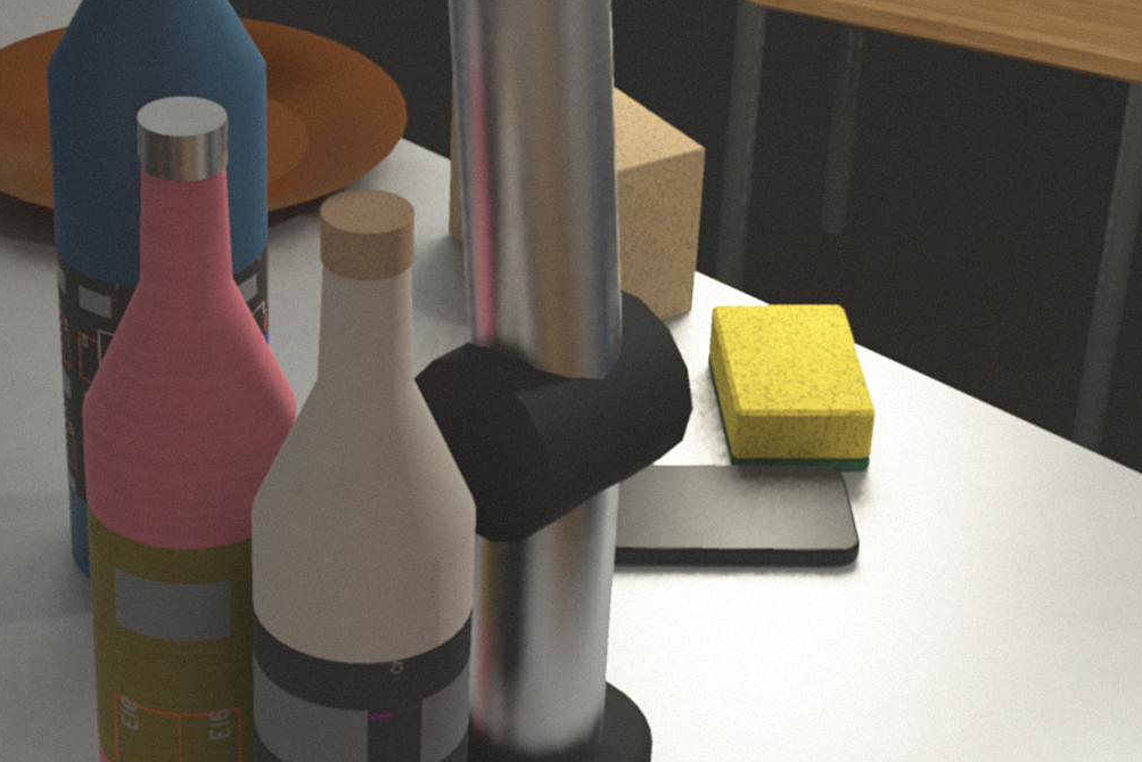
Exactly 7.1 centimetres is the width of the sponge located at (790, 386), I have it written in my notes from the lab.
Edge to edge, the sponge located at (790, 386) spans 7.1 centimetres.
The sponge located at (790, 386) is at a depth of 128.9 centimetres.
